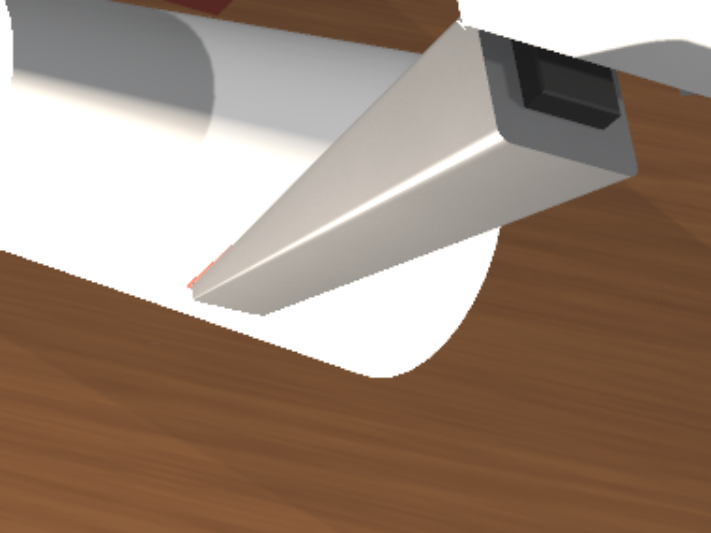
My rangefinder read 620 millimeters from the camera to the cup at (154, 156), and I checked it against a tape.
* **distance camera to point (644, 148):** 1225 millimeters
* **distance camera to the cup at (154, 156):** 620 millimeters
